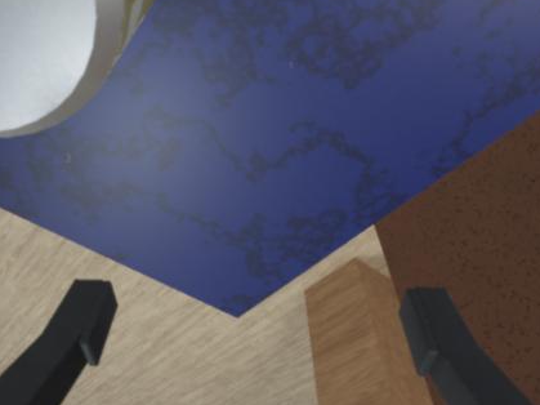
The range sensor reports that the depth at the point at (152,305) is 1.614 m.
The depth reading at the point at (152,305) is 1.614 m.
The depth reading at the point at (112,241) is 0.271 m.
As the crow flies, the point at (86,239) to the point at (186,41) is 0.155 m.
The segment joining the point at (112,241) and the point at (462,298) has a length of 0.43 m.
